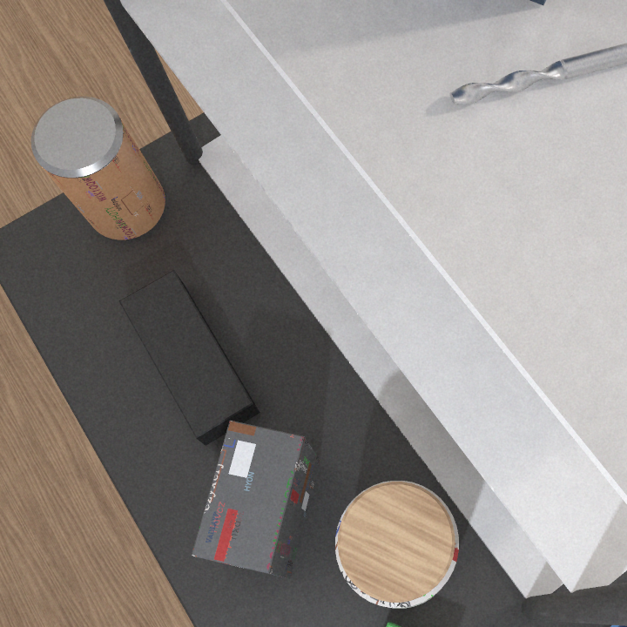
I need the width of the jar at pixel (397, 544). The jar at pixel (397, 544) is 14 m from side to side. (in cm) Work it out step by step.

14 m can't be right, so I'll go by the picture.
Distance from the camera ≈ 56.5 cm
Endpoints: (335, 544), (458, 544)
Size in pixels = 458 - 335 = 123 px
Focal length ≈ 910 px
True size = distance from the camera * size in pixels / focal length = 56.5 * 123 / 910 = 7.6 cm
